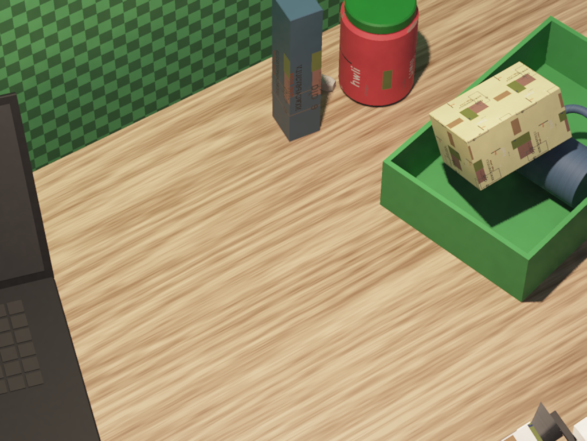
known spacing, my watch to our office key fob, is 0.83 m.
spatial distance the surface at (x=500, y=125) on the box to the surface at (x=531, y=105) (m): 0.04
